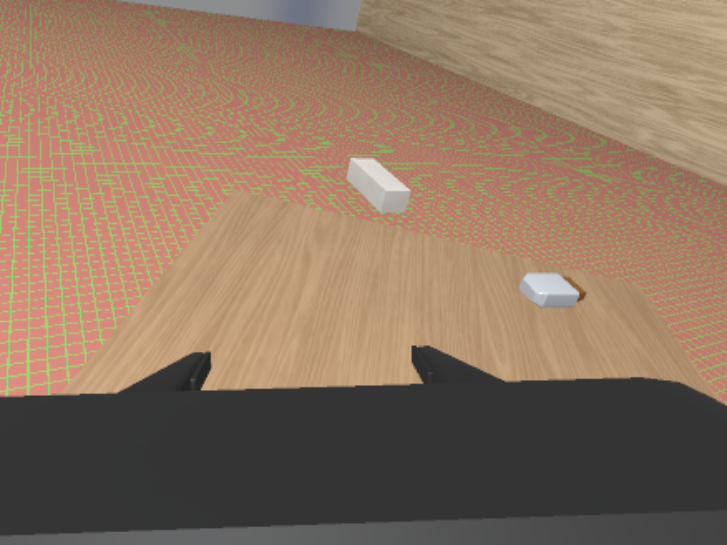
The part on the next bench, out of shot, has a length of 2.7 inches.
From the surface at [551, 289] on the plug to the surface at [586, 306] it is 1.5 inches.
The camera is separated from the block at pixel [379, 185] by 17.9 inches.
